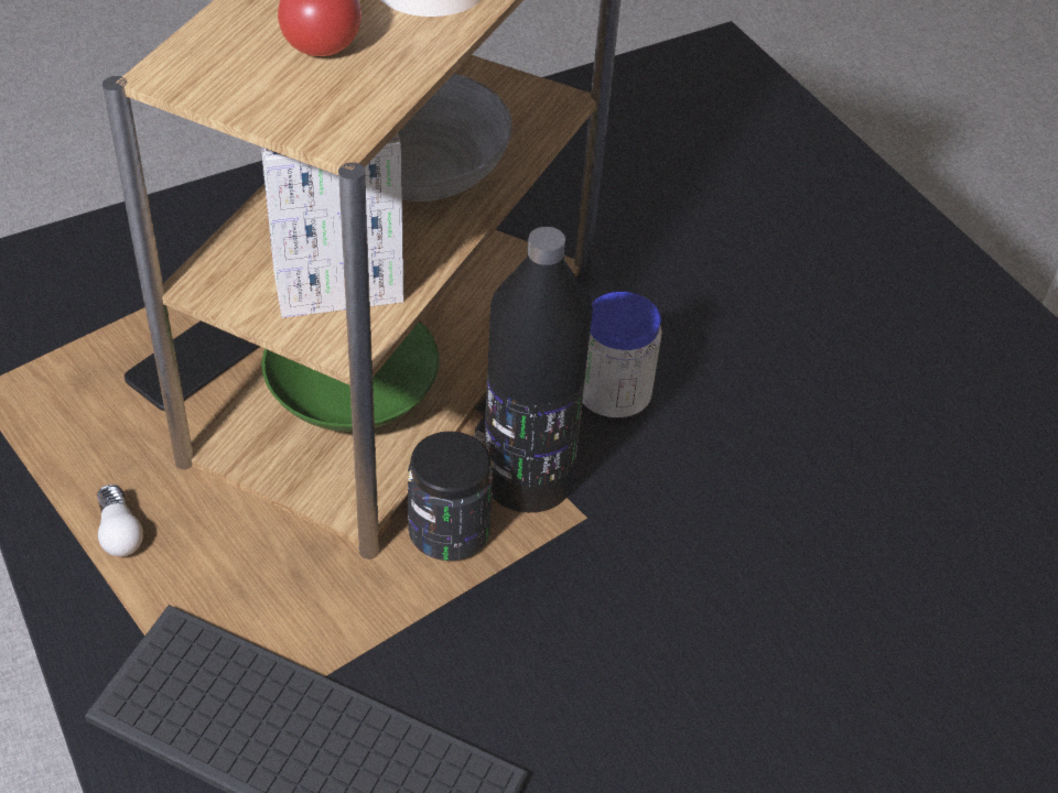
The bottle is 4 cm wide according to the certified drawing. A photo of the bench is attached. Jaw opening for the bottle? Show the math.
Real span ≈ 4.0 cm (given)
There's nothing to calculate: the width is 4.0 cm.
